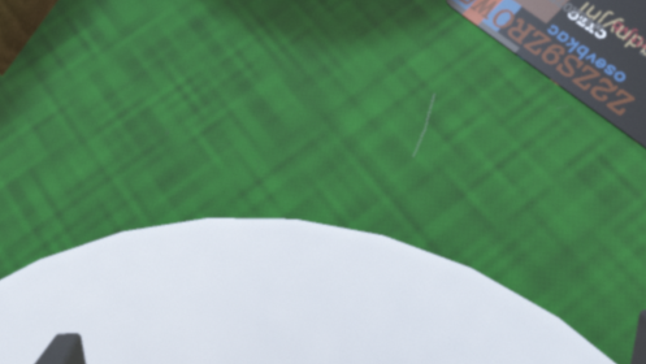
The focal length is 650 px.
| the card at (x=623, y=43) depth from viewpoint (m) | 0.18 |
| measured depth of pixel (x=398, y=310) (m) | 0.14 |
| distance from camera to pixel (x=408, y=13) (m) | 0.19 |
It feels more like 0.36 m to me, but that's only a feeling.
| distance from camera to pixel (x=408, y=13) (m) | 0.19 |
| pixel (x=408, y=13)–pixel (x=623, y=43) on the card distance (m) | 0.06 |
